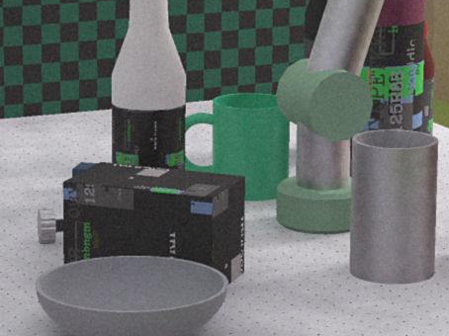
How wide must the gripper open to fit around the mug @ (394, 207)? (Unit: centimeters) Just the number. 7
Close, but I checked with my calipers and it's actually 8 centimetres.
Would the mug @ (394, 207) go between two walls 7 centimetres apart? No.
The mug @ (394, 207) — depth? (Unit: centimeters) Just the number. 198
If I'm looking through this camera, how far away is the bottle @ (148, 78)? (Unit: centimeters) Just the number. 206
